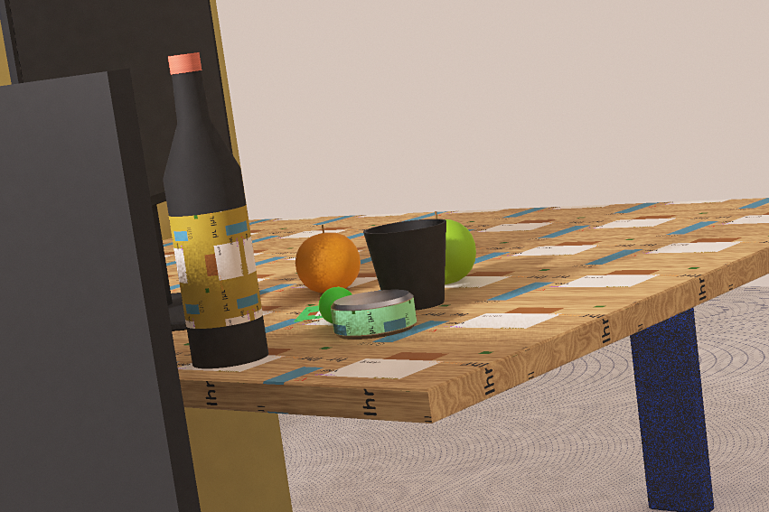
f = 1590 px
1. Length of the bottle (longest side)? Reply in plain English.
Roughly 0.3 m.
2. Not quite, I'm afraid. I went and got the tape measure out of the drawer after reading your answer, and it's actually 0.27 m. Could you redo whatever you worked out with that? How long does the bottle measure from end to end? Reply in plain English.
0.27 m.
